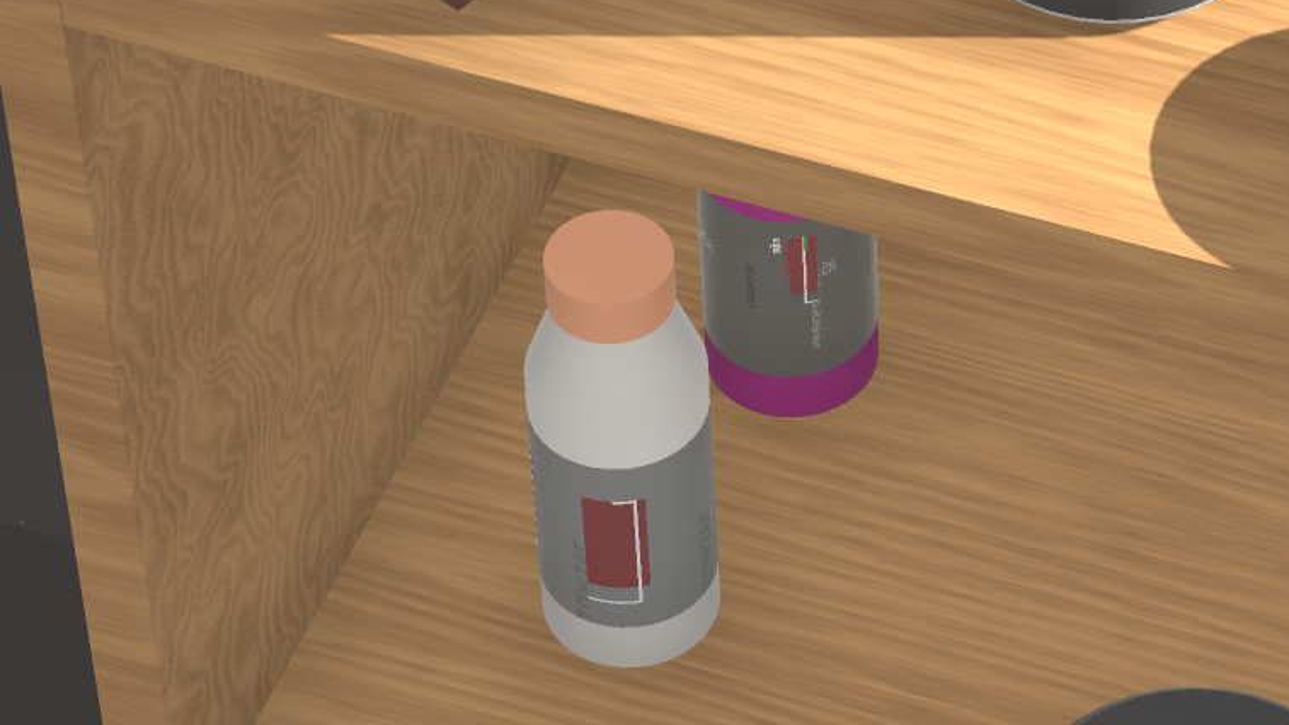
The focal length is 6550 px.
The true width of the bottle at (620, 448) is 0.04 metres.
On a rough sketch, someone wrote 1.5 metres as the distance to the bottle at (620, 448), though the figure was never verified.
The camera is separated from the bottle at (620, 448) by 1.51 metres.
